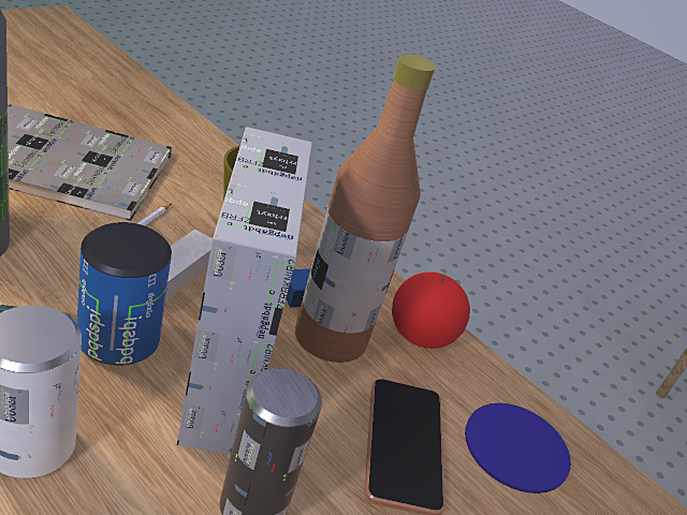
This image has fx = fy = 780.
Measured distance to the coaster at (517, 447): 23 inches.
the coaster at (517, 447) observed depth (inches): 23
